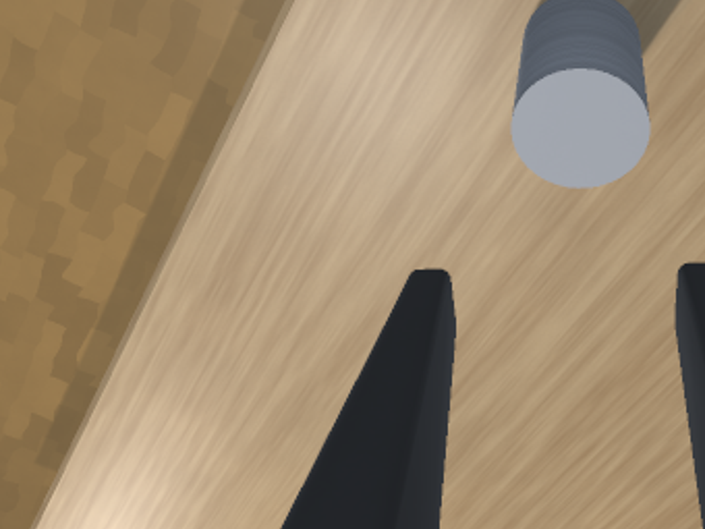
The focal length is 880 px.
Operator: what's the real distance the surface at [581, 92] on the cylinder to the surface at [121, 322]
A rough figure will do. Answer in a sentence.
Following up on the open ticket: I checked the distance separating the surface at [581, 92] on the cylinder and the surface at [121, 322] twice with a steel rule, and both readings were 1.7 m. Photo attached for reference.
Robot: It's 1.7 m, as stated.
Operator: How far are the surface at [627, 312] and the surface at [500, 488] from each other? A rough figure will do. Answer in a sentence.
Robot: It comes to 0.13 m.
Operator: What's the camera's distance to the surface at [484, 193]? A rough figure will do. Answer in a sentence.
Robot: The depth is 0.31 m.
